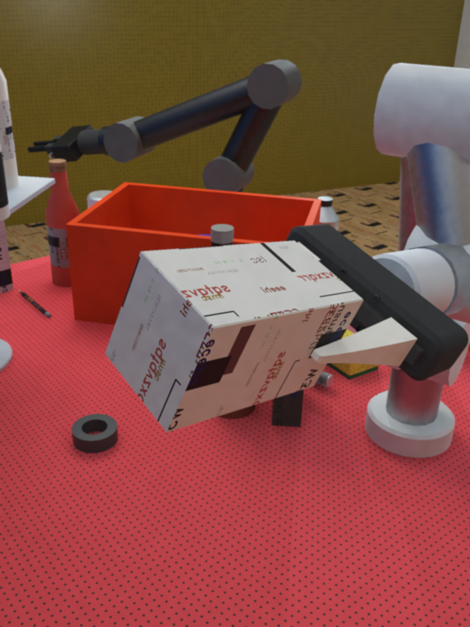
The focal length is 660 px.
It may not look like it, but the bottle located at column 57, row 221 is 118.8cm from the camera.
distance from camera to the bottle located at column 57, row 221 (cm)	118.8
